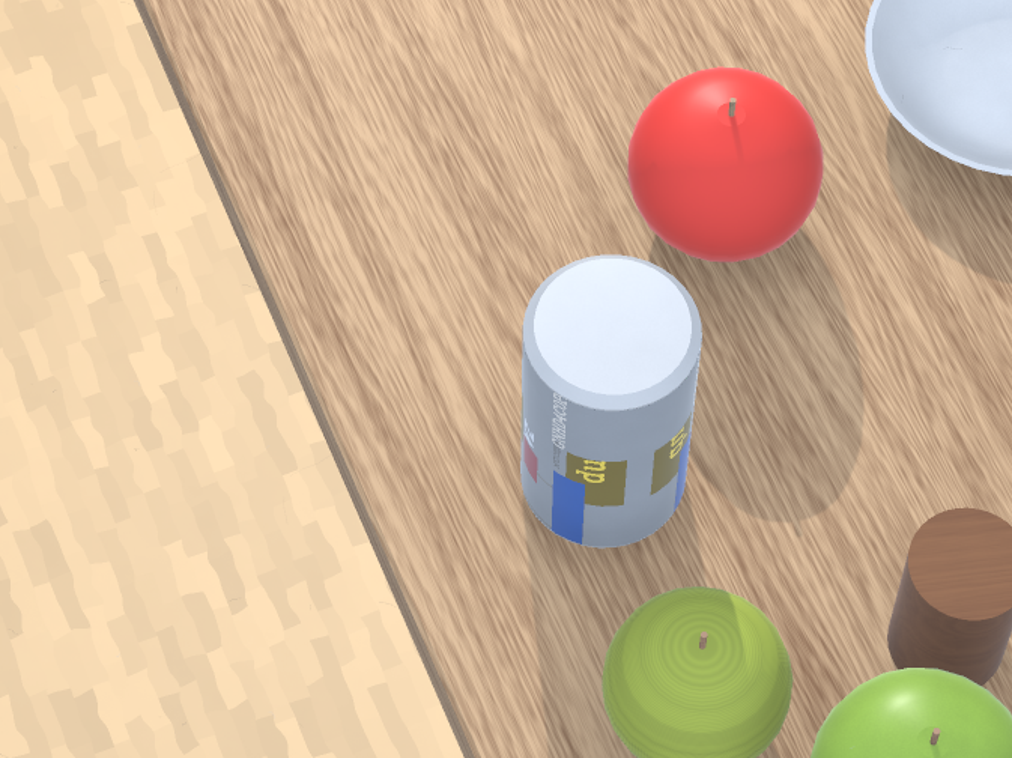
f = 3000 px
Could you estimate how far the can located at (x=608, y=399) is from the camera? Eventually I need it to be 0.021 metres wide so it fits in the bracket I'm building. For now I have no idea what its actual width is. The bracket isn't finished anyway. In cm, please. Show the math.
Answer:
Actual size ≈ 6.4 cm
Endpoints: (523, 399), (694, 402)
Size in pixels = √((694 - 523)² + (402 - 399)²) = 171 px
Distance from the camera = focal length × actual size / size in pixels = 3000 × 6.4 / 171 = 112.3 cm
